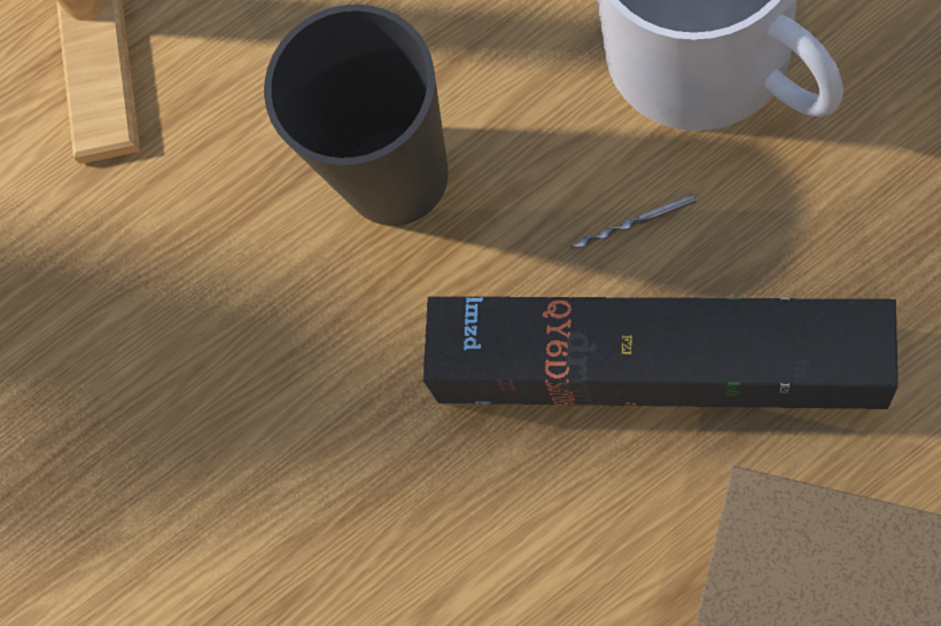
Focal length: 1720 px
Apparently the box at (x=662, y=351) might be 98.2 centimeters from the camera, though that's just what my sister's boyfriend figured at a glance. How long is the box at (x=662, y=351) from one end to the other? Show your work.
Distance from the camera ≈ 71.9 cm
Opposite edges: (425, 351), (896, 354)
Span in pixels = √((896 - 425)² + (354 - 351)²) = 471 px
Actual span = distance from the camera × span in pixels / focal length = 71.9 × 471 / 1720 = 19.7 cm
